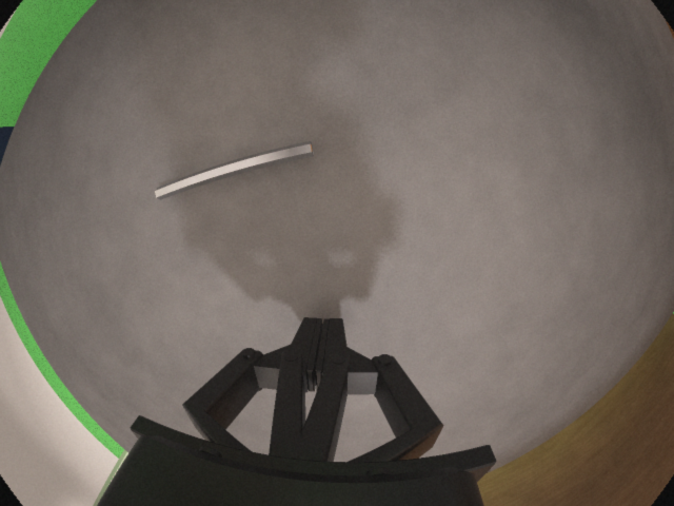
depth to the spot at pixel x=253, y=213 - 4 inches
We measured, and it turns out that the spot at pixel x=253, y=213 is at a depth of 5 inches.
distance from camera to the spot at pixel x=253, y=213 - 5 inches
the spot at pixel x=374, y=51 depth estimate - 4 inches
